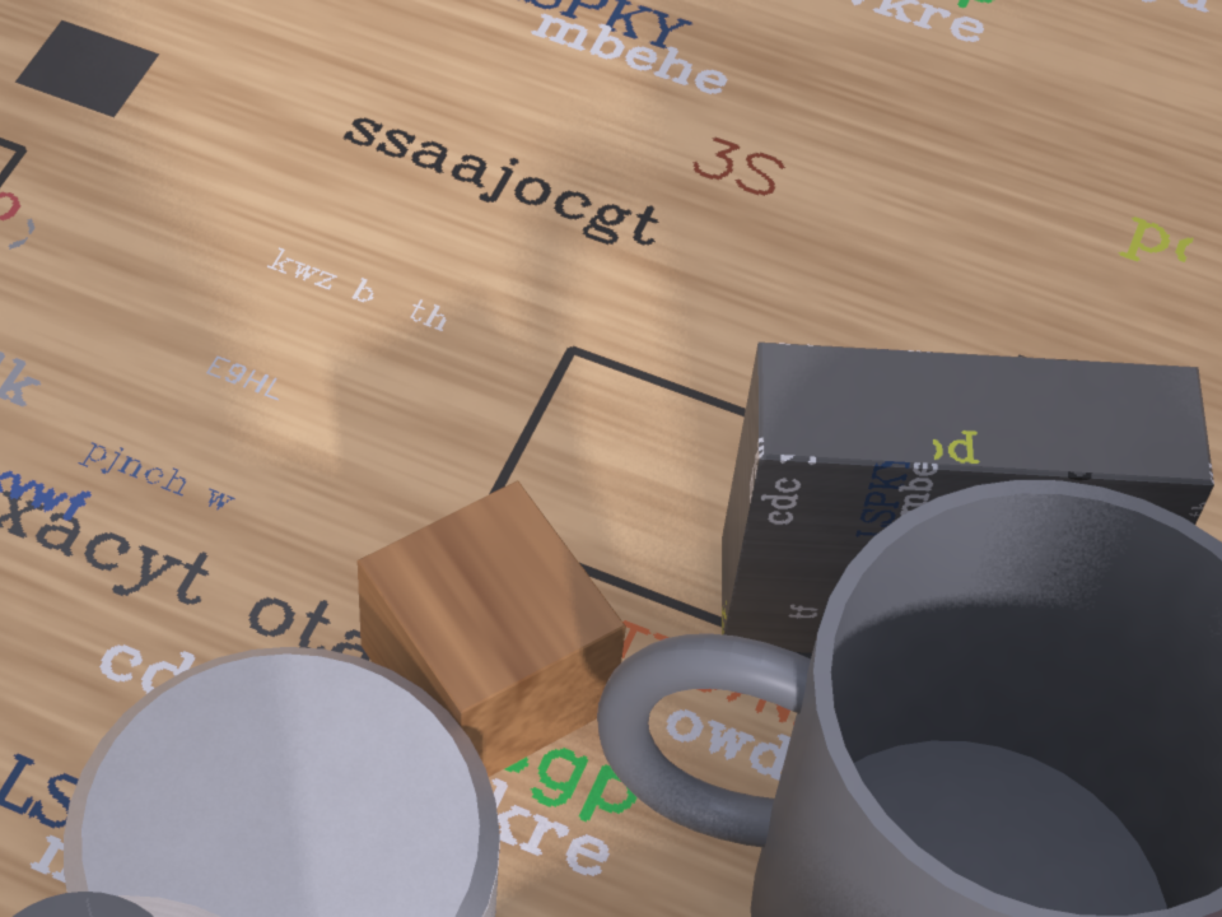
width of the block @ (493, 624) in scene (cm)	4.2
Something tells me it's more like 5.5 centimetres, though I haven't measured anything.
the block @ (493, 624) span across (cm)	4.2
